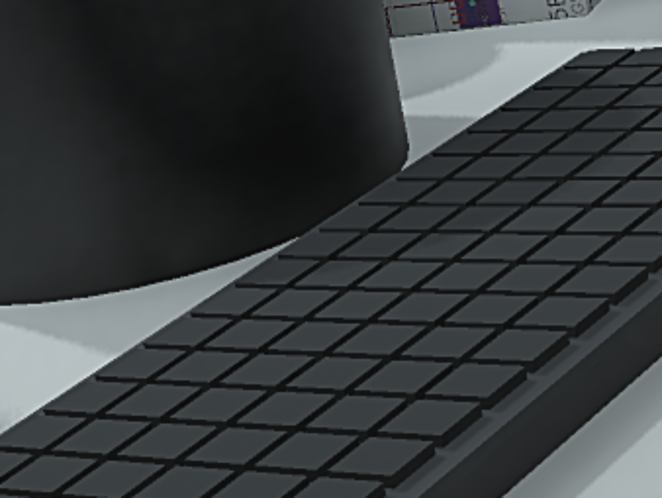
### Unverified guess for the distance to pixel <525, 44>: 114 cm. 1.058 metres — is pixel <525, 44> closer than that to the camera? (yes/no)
yes

